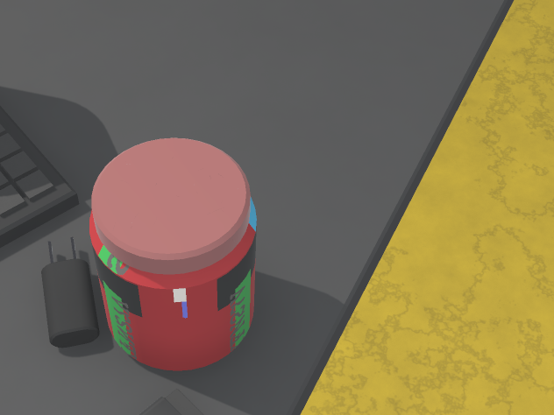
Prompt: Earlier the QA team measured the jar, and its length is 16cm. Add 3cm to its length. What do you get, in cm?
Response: 19

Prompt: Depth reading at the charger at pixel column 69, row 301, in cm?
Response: 65.3

